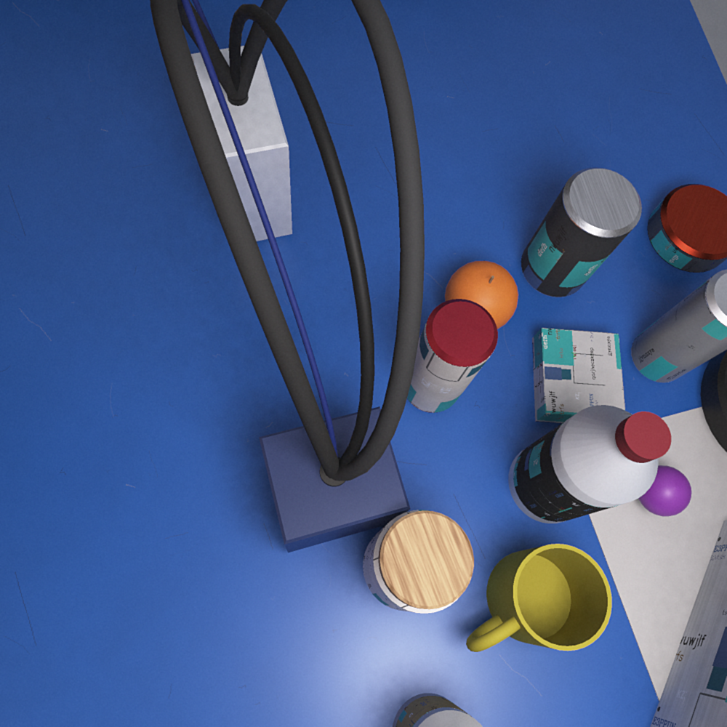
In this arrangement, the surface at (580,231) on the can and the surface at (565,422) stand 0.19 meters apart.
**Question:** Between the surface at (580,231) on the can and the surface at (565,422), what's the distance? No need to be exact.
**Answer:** According to the information above, 0.19 meters.

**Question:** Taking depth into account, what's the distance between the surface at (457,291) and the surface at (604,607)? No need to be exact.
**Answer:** It comes to 0.32 meters.

